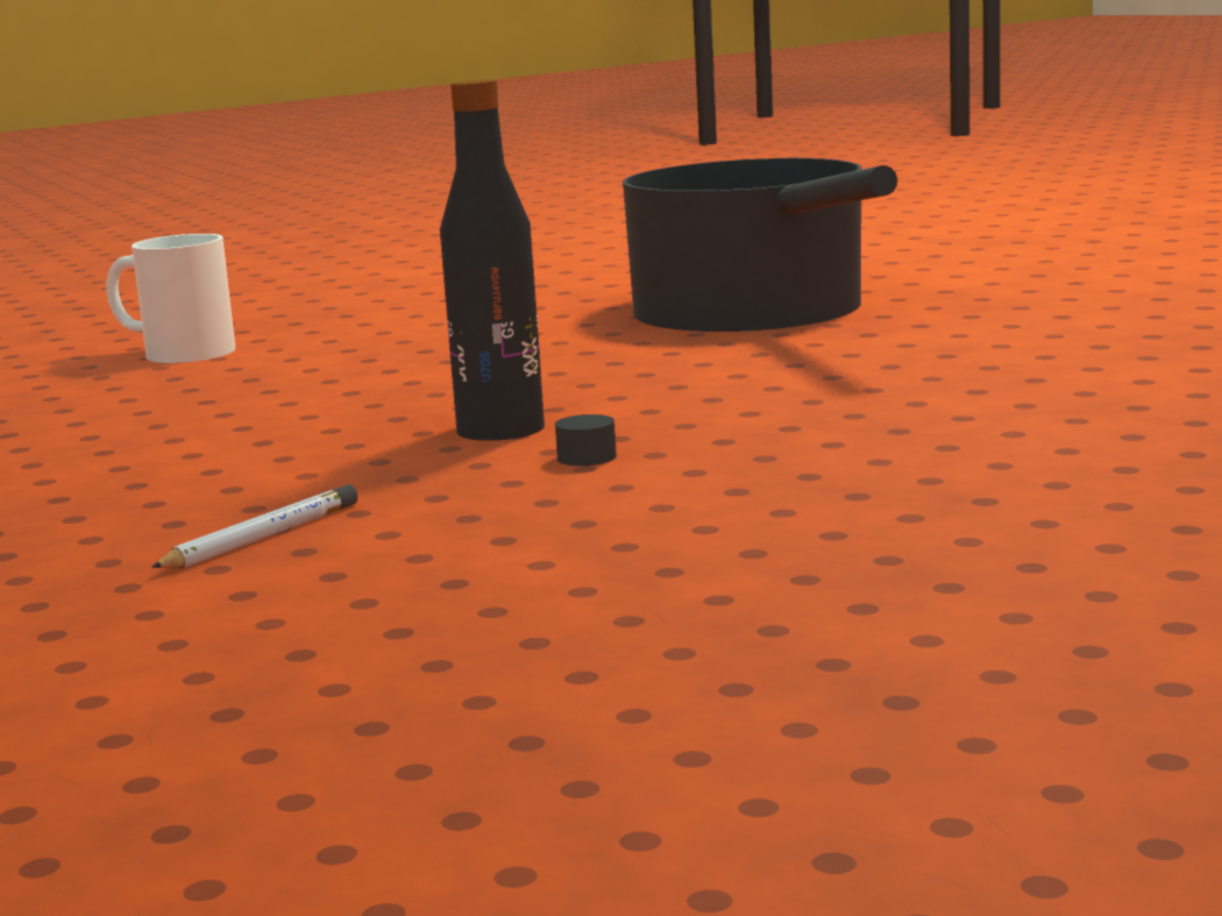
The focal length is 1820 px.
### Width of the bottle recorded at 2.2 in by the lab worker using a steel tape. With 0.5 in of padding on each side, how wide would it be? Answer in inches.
It works out to 3.2 in.

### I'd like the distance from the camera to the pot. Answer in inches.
The camera is separated from the pot by 54.8 in.

